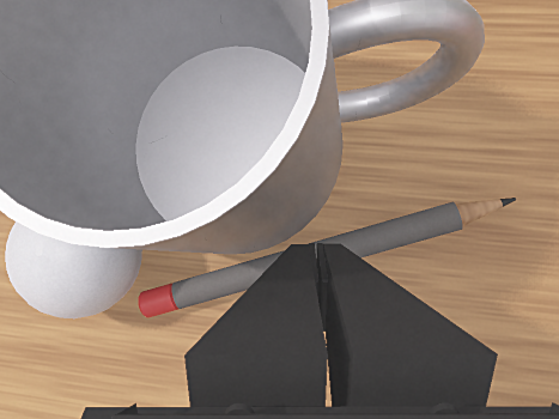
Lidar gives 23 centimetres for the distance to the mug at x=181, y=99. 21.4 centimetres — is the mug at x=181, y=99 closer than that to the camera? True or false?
False
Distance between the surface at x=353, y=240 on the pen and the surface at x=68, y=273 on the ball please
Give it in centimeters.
10.6 centimetres
